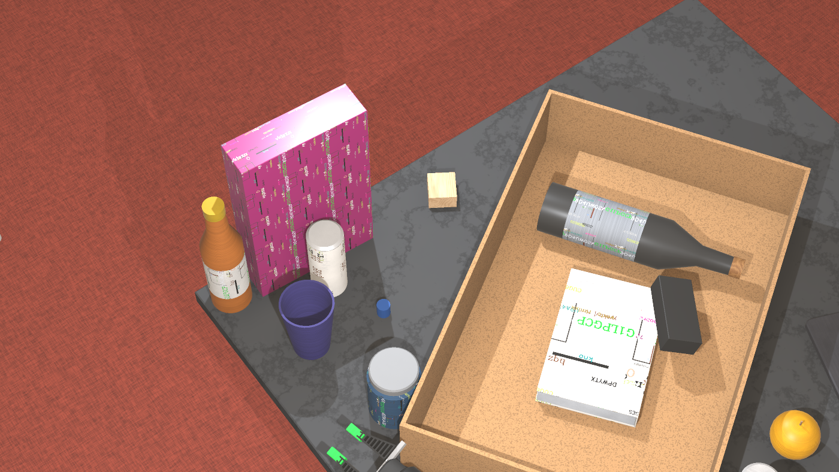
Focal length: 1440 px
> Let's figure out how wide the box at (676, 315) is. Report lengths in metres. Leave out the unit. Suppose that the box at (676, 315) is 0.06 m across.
0.06
